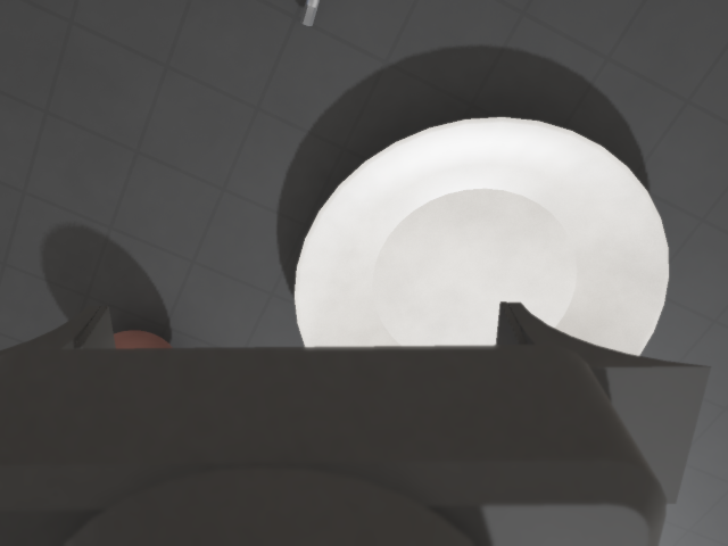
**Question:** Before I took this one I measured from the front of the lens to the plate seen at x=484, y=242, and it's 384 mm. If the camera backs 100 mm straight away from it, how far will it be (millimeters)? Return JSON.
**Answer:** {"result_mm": 484}

